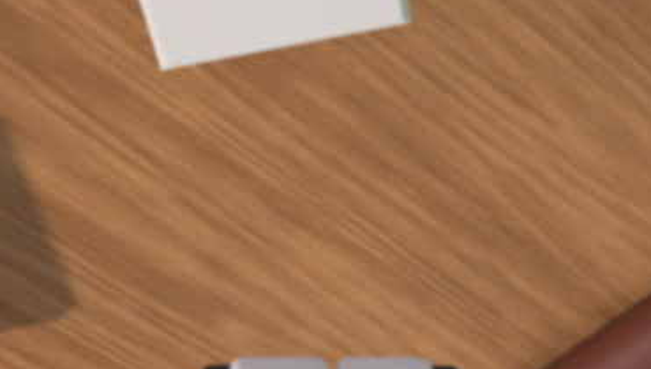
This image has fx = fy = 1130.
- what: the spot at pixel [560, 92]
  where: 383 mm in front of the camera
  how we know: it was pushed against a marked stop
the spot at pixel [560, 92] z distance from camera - 383 mm
